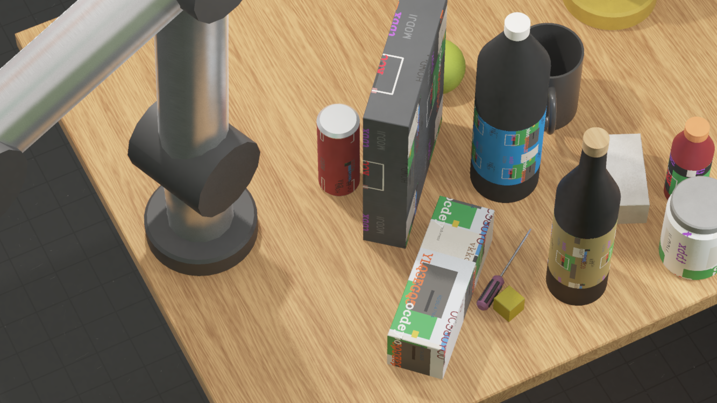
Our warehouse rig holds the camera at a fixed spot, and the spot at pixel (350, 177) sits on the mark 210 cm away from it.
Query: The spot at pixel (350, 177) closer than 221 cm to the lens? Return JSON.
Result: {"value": true}
